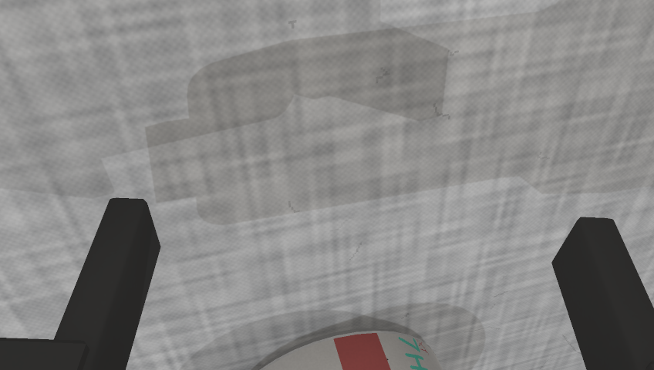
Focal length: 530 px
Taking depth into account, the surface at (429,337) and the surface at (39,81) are 16 cm apart.
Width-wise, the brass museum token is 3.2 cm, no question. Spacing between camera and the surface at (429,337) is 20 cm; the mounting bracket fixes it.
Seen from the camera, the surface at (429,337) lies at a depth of 20 cm.
